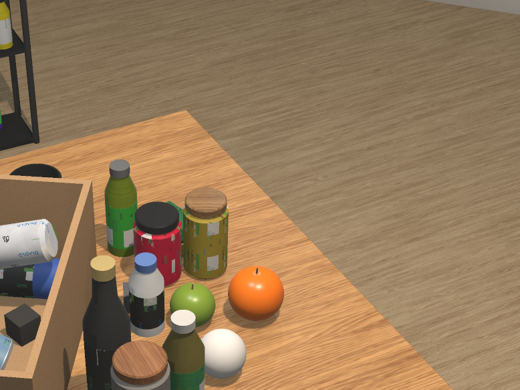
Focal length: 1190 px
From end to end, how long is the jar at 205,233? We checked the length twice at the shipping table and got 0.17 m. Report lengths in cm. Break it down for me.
True size ≈ 17.0 cm, as given
So the length is 17.0 cm.
